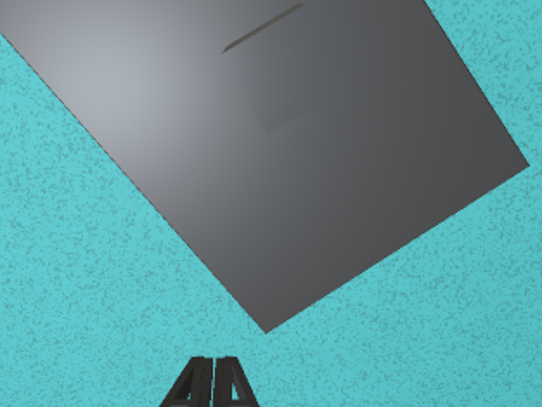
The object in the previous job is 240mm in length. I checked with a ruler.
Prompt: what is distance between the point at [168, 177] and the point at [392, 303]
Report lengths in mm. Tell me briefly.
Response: Roughly 186mm in a straight line.

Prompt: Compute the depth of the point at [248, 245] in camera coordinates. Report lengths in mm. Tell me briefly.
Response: Close to 270mm.

